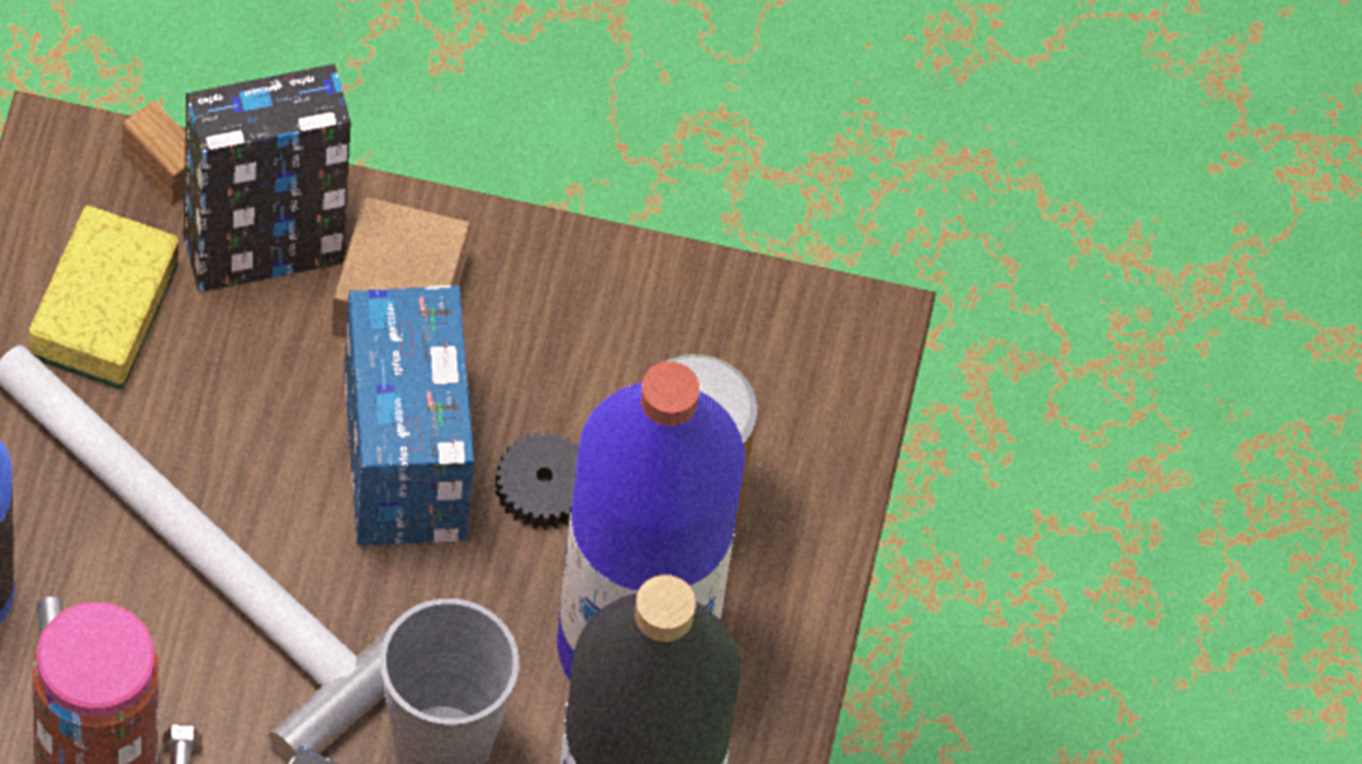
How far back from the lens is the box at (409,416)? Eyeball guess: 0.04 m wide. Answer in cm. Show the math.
Actual size ≈ 6.6 cm
Edge pixels: (347, 420), (467, 411)
Size in pixels = √((467 - 347)² + (420 - 411)²) = 120 px
Focal length ≈ 8210 px
Distance = focal length · actual size / size in pixels = 8210 · 6.6 / 120 = 451.6 cm
